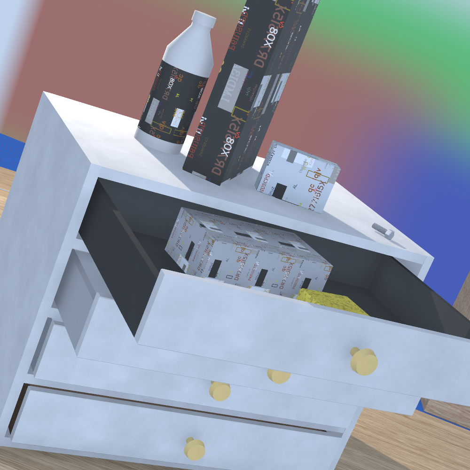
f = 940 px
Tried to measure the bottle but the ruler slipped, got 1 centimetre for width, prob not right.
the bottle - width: 6 centimetres
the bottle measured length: 19 centimetres
